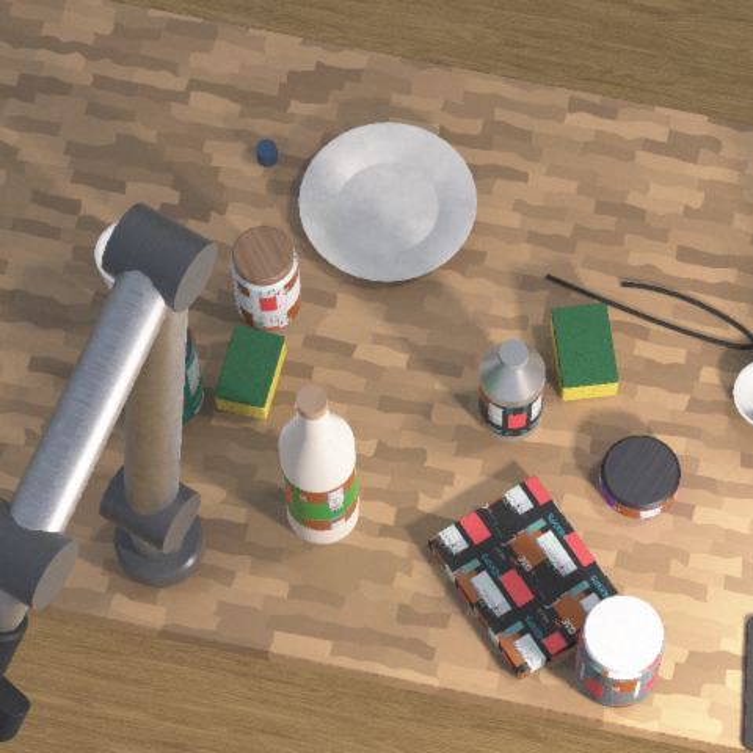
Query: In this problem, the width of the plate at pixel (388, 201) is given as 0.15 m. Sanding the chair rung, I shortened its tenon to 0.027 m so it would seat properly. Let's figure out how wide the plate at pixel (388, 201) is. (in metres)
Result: 0.15 m.
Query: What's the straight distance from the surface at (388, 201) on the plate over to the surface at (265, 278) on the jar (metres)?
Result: 0.18 m.
